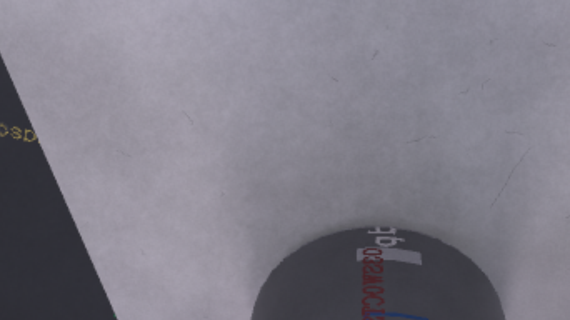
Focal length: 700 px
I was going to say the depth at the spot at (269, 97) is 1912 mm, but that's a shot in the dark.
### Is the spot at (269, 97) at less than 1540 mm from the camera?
yes

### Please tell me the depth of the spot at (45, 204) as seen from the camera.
roughly 203 mm

